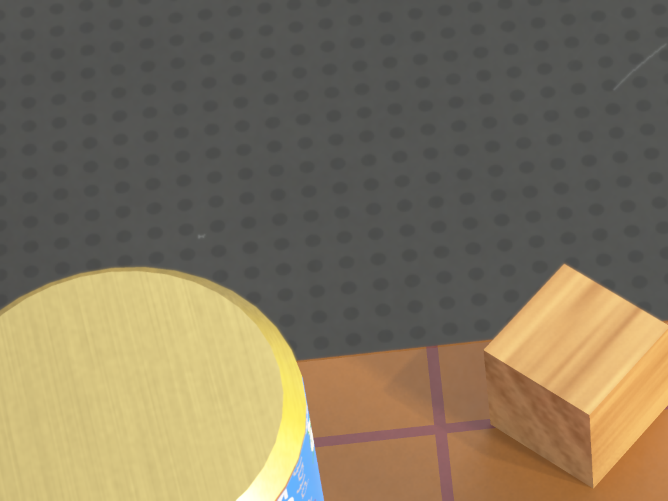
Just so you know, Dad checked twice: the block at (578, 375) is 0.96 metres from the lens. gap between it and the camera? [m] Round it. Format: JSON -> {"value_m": 0.96}
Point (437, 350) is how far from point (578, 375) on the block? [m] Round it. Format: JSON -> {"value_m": 0.07}
